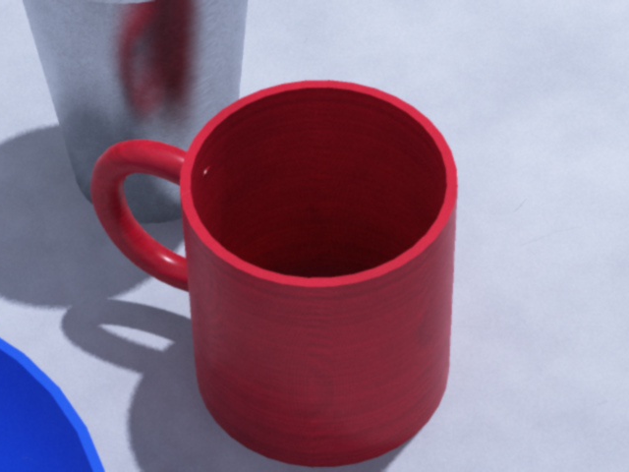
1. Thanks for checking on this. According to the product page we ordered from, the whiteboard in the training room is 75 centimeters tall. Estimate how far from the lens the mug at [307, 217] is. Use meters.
0.724 meters.
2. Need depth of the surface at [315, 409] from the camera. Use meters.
0.674 meters.
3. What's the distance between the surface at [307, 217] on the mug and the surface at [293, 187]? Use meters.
0.015 meters.
